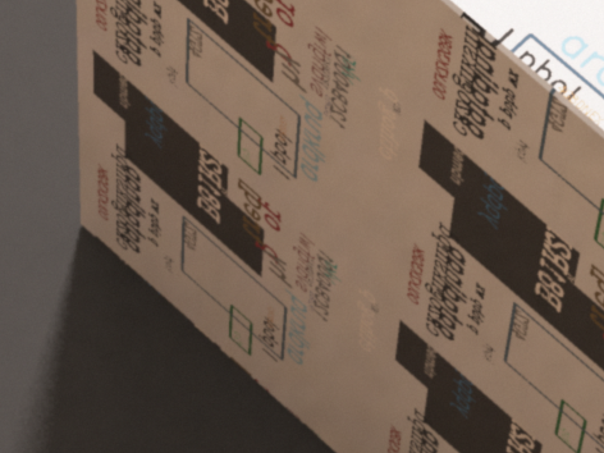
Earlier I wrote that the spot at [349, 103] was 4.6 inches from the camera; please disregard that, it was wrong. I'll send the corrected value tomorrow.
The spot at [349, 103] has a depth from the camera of 33.7 inches.
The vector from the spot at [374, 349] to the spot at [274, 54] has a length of 3.5 inches.
